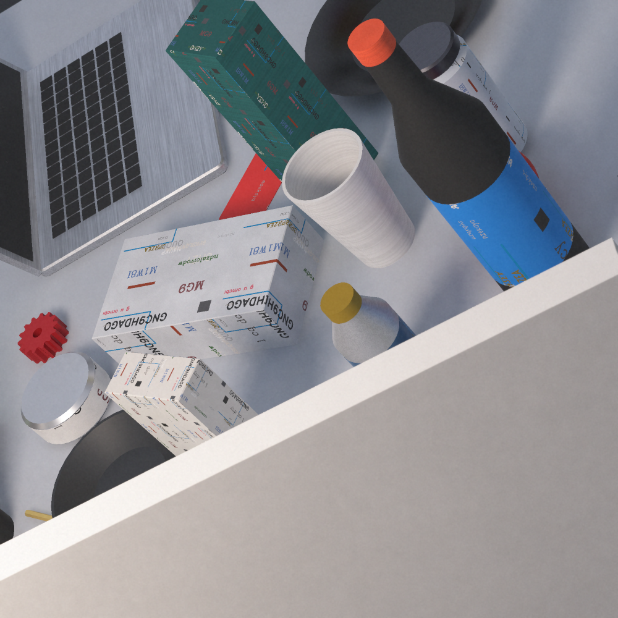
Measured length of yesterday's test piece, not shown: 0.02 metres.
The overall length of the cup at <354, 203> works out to 0.13 metres.
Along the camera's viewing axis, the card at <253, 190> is 1.79 metres out.
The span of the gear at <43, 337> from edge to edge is 0.05 metres.
